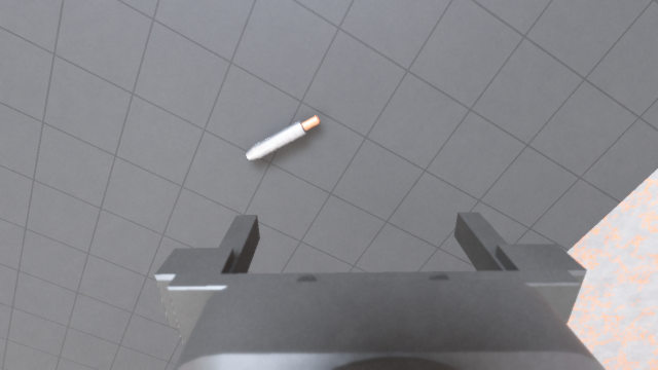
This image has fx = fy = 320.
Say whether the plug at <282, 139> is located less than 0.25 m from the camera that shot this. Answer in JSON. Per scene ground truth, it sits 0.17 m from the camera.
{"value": true}
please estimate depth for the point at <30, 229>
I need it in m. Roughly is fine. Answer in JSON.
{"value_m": 0.21}
